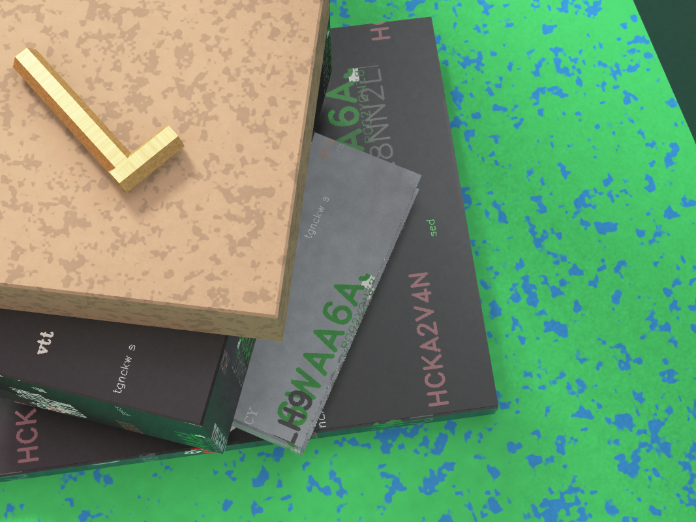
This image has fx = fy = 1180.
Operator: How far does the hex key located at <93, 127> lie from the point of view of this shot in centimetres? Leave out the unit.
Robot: 35.6
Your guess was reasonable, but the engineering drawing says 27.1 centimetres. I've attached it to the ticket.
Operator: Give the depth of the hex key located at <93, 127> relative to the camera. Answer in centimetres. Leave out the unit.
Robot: 27.1
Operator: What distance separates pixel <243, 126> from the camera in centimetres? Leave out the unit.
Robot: 27.8
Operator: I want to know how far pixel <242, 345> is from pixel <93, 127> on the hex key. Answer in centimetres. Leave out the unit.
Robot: 7.7
